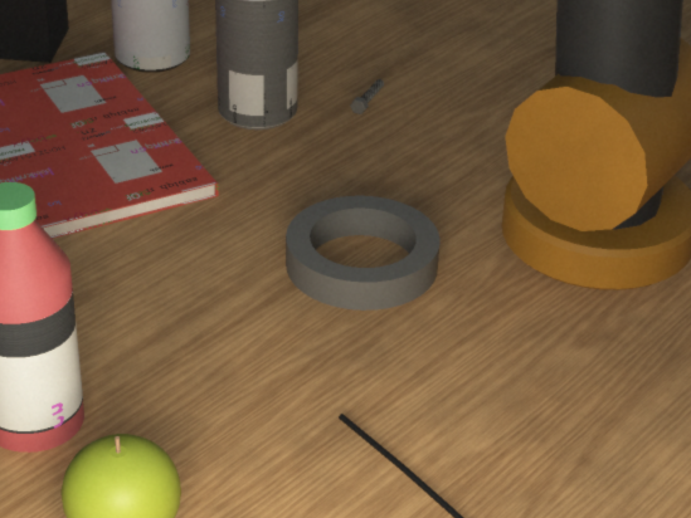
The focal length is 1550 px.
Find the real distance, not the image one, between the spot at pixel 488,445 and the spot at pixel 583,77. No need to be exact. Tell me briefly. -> Roughly 10 inches.
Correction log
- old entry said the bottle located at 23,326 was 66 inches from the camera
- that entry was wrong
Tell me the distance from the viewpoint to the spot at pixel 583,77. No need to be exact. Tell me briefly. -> 41 inches.
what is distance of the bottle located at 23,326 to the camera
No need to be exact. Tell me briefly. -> Roughly 35 inches from the viewpoint.
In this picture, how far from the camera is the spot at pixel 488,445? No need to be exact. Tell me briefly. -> Around 38 inches.
